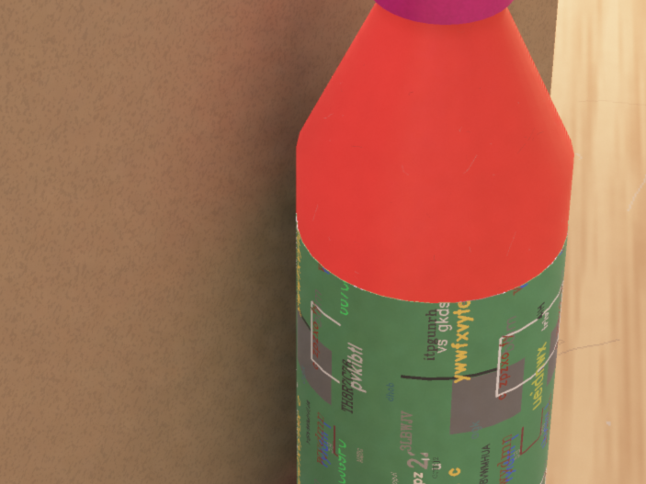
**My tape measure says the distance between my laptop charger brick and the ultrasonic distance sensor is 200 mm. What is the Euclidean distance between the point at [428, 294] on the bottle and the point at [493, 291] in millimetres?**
14

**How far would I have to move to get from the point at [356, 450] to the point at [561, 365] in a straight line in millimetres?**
128

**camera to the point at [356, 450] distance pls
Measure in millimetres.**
504

